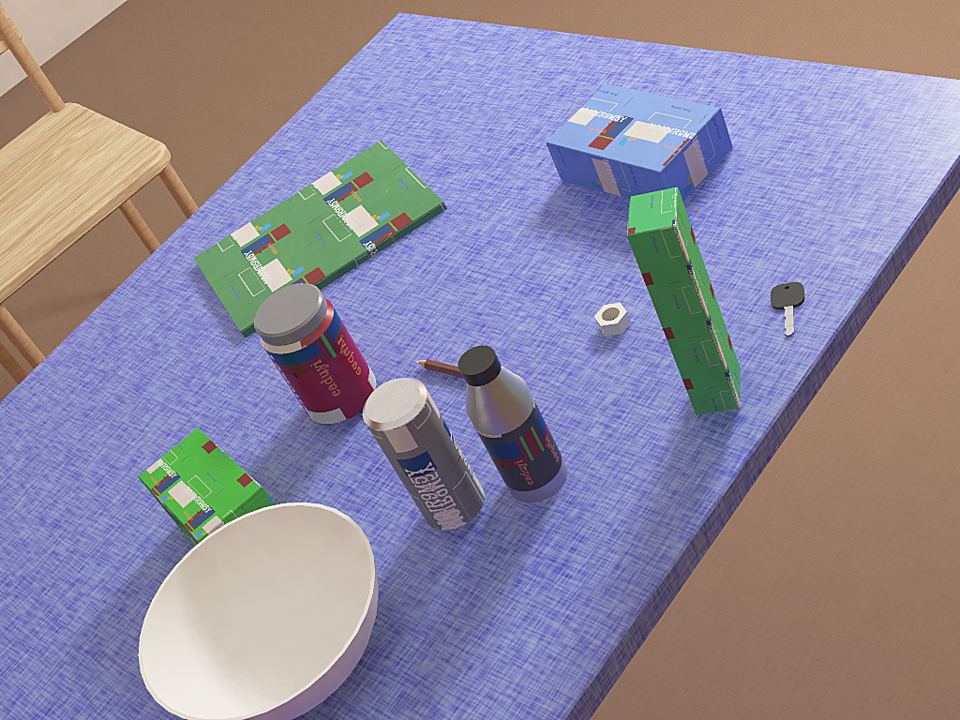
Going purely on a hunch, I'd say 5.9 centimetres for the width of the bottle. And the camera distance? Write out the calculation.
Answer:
Actual span ≈ 5.0 cm
Edge pixels: (480, 438), (538, 409)
Span in pixels = √((538 − 480)² + (438 − 409)²) = 65 px
Focal length ≈ 1430 px
Depth = focal length × actual span / span in pixels = 1430 × 5.0 / 65 = 110.0 cm
